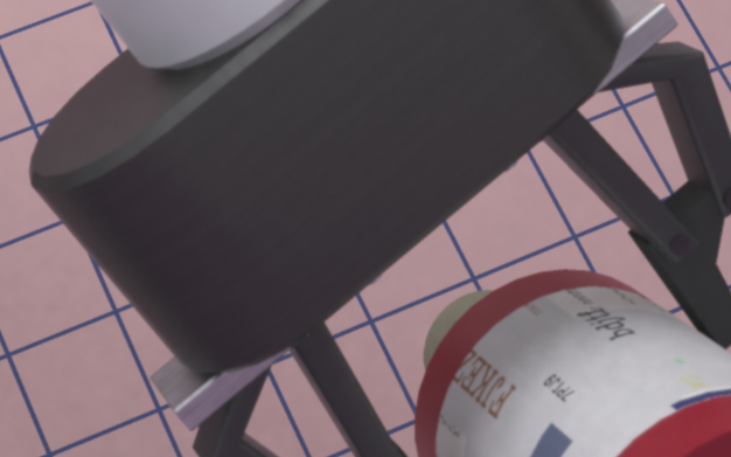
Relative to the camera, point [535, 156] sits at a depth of 704 millimeters.
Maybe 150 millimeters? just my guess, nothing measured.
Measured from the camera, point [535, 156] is 704 millimeters away.
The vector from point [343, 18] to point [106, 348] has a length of 272 millimeters.
